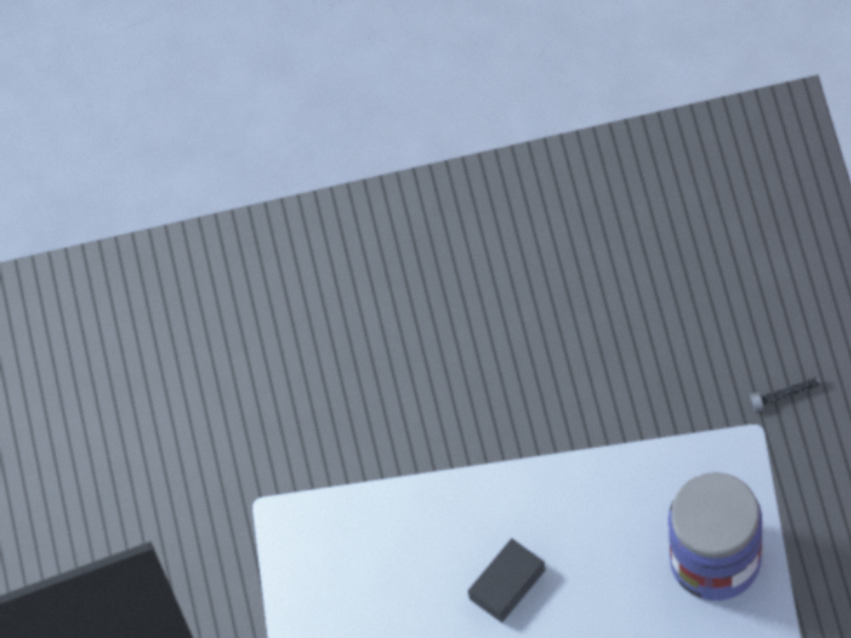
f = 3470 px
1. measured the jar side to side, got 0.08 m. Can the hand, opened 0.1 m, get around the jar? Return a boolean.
True
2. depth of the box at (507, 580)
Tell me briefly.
Depth: 3.11 m.
